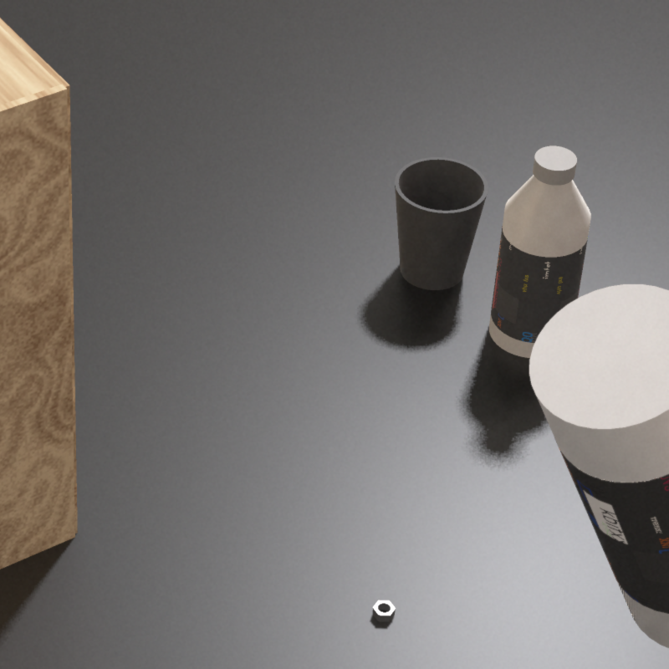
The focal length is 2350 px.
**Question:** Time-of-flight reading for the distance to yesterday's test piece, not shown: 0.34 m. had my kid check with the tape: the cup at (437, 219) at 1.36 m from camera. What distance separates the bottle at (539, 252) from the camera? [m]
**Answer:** 1.31

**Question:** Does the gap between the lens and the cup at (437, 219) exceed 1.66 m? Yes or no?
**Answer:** no

